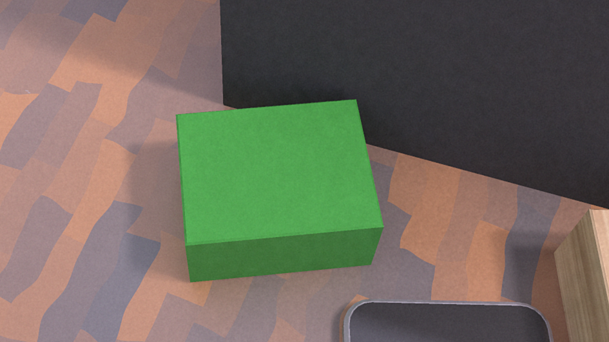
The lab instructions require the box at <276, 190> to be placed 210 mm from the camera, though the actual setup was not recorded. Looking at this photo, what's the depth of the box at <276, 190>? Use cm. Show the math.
True span ≈ 7.0 cm
Opposite edges: (182, 198), (373, 181)
Apparent span = √((373 − 182)² + (198 − 181)²) = 192 px
Focal length ≈ 810 px
Depth = focal length × true span ÷ apparent span = 810 × 7.0 ÷ 192 = 29.5 cm
